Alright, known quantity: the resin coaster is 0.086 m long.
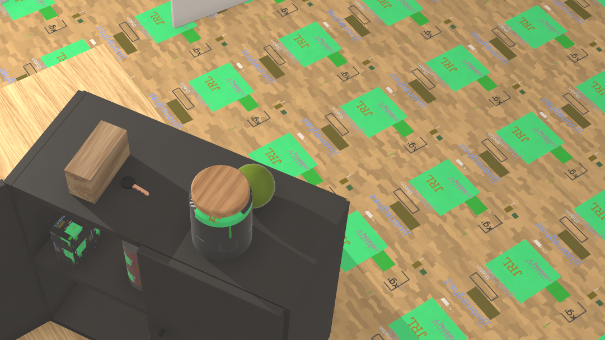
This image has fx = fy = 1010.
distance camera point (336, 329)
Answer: 2.62 m
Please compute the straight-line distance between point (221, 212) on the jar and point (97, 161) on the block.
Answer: 0.24 m
